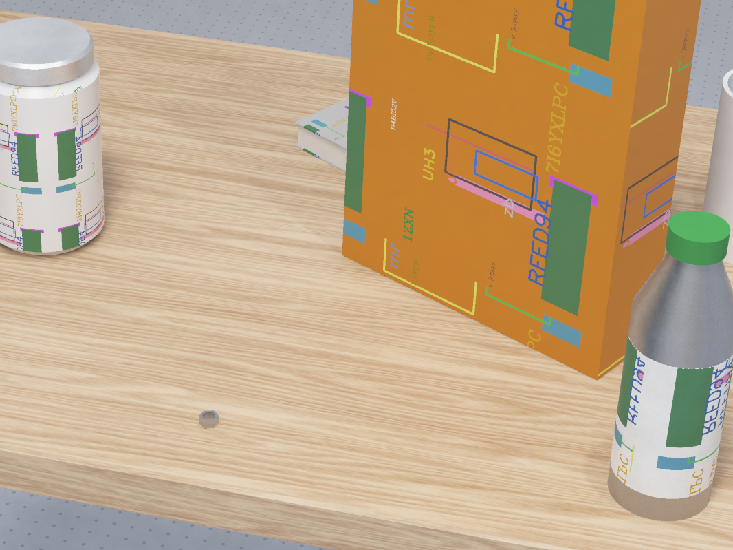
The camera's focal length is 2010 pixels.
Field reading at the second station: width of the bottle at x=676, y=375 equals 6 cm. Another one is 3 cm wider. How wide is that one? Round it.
That comes to 9 cm.
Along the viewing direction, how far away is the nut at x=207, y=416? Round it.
Depth: 124 cm.
